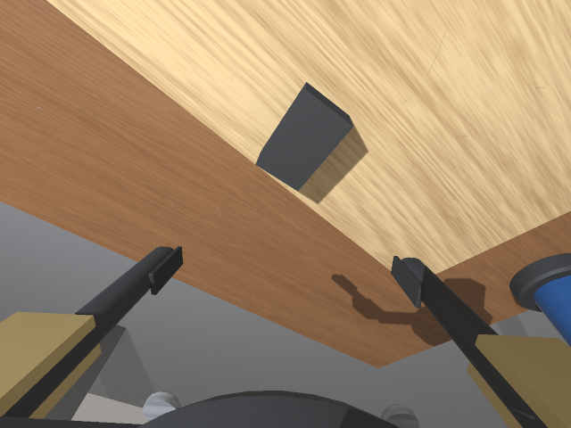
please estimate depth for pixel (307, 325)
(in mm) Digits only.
430
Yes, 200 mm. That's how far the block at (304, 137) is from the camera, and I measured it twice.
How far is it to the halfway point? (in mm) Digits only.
100
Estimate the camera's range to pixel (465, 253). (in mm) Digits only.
295
